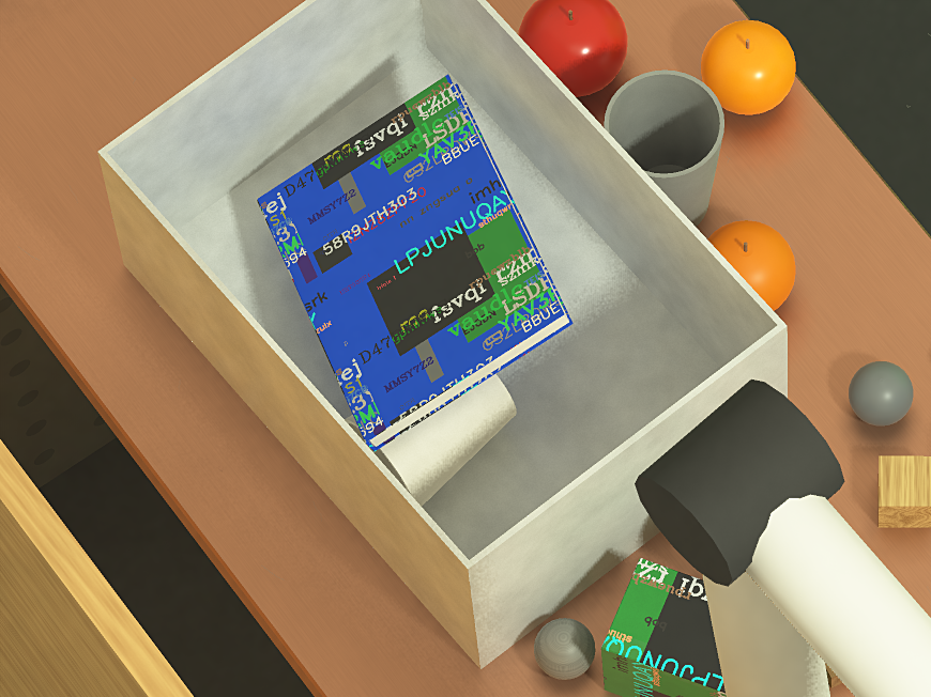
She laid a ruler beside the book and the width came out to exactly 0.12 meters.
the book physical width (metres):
0.12
